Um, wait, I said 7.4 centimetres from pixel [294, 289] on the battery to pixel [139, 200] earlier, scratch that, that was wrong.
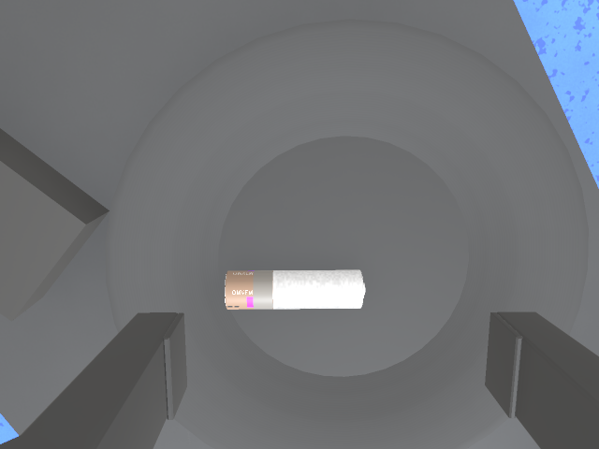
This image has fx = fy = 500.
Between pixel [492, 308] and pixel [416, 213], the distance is 4.7 centimetres.
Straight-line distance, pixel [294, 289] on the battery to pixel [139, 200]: 6.2 centimetres.
